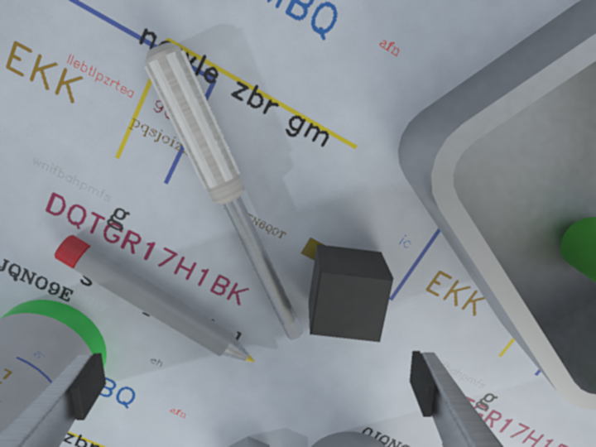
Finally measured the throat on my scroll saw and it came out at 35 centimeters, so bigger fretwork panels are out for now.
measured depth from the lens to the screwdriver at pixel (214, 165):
20.3 centimeters
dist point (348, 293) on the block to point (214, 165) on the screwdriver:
8.5 centimeters
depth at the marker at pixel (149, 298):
22.9 centimeters
